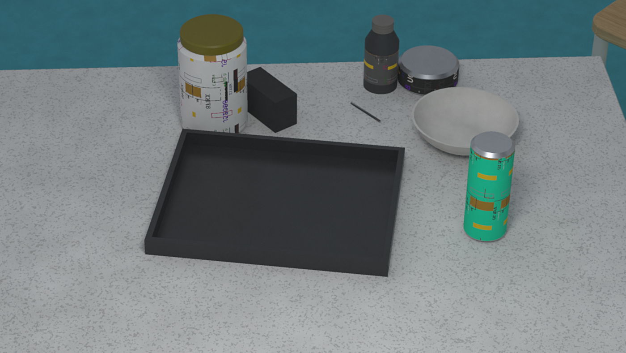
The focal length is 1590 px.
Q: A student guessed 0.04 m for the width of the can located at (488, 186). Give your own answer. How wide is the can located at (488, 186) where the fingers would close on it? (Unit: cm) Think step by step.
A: Depth ≈ 191.4 cm
Opposite edges: (466, 184), (510, 188)
Size in pixels = √((510 − 466)² + (188 − 184)²) = 44 px
Physical size = depth × size in pixels / focal length = 191.4 × 44 / 1590 = 5.3 cm
